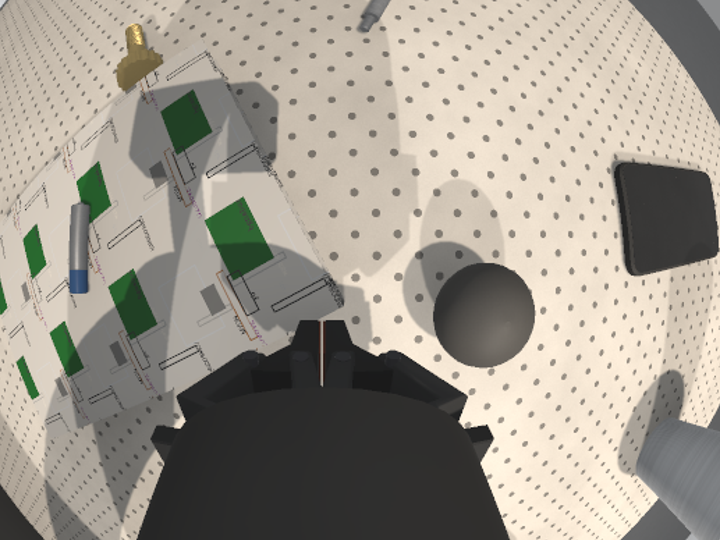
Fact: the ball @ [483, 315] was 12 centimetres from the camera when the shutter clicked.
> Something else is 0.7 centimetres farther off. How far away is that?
12.7 centimetres
